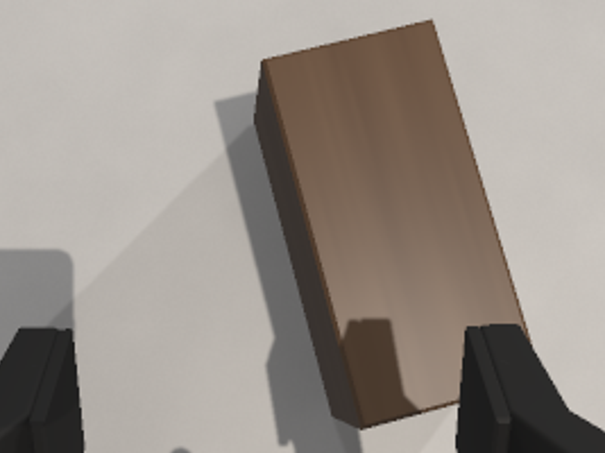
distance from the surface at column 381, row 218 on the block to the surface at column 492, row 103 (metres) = 0.079
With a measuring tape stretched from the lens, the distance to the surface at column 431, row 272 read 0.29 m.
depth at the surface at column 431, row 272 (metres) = 0.29
